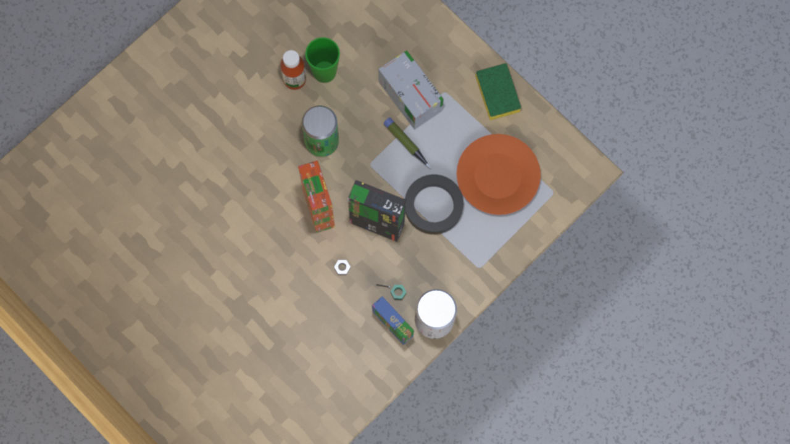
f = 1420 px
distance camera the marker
~2.72 m.
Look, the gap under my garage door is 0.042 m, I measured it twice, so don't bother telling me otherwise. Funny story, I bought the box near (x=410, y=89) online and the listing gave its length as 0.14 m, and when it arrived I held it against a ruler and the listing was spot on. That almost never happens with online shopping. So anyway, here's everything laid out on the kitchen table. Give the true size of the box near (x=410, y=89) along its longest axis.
0.14 m.
